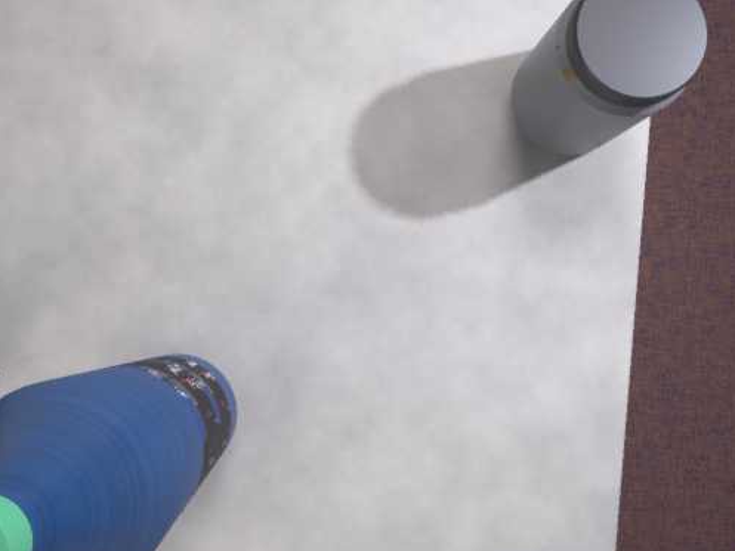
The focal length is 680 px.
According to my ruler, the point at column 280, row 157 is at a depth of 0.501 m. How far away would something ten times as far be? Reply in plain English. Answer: Going by the figure you gave, it's 5.01 m.
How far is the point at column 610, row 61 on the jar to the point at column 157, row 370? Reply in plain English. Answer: It comes to 0.306 m.
